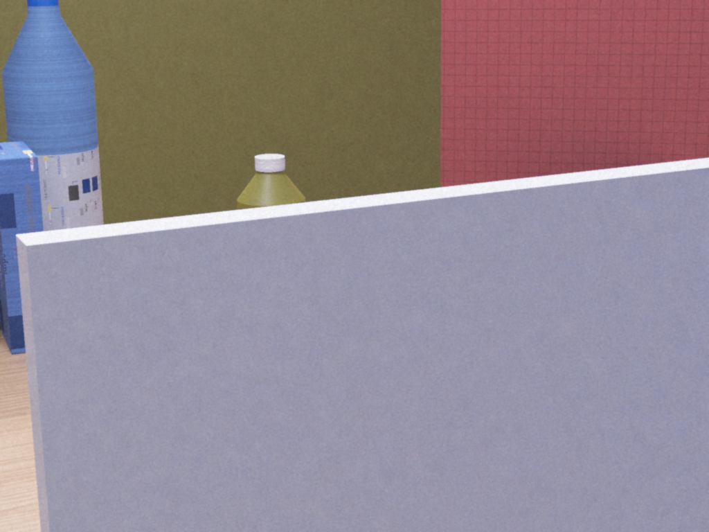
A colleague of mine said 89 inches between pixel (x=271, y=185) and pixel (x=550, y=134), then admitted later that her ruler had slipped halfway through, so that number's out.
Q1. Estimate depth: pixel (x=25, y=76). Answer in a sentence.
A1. That's 47.8 inches.

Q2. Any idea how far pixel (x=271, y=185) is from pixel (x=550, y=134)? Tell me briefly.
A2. Estimated: 107.5 inches.

